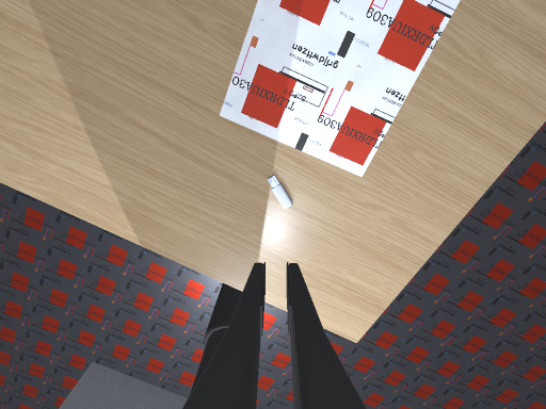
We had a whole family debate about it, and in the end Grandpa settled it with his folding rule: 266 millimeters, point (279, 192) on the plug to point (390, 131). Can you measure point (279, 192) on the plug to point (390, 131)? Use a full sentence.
The 3D distance between point (279, 192) on the plug and point (390, 131) comes to 266 millimeters.
